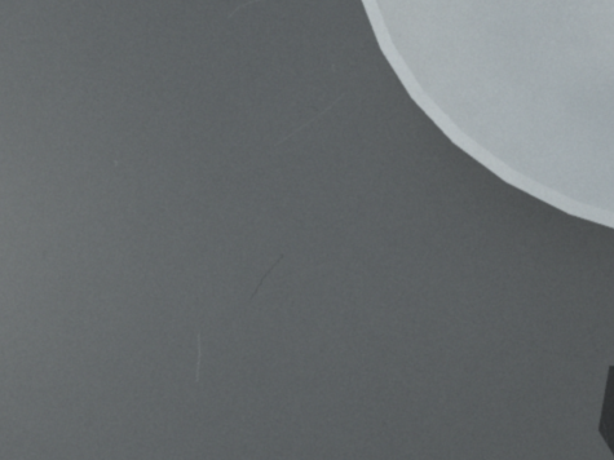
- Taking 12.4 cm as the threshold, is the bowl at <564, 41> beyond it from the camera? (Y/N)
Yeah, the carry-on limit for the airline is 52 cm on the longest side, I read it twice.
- Y
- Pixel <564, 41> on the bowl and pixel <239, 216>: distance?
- A string stretched from pixel <564, 41> on the bowl to pixel <239, 216> would measure 10.7 cm.
